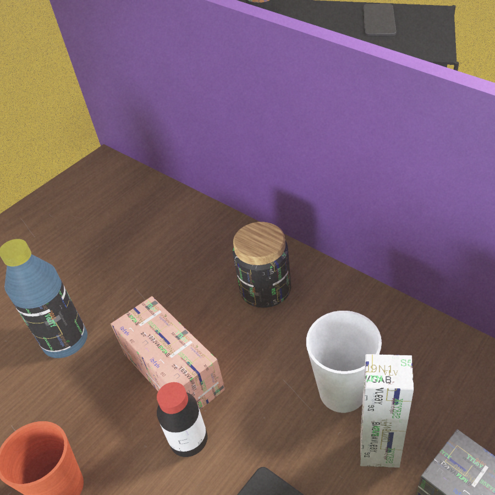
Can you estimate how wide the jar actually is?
69 mm, roughly.
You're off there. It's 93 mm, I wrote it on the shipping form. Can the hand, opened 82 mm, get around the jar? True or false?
False
